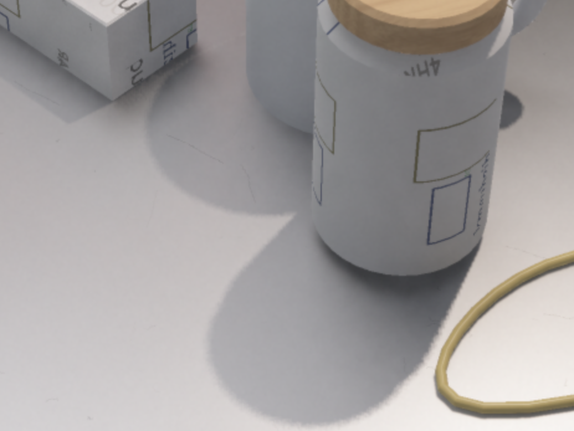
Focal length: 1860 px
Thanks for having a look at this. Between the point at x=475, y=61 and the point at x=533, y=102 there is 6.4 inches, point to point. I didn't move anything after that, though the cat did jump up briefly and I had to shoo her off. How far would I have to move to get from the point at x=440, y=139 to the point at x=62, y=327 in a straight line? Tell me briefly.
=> It comes to 6.7 inches.
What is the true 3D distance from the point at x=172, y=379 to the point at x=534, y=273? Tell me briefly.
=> Straight line: 6.1 inches.
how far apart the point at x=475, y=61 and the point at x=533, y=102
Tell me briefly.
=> According to the information above, 6.4 inches.
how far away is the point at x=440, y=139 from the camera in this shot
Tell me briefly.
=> The camera is 27.5 inches from the point at x=440, y=139.
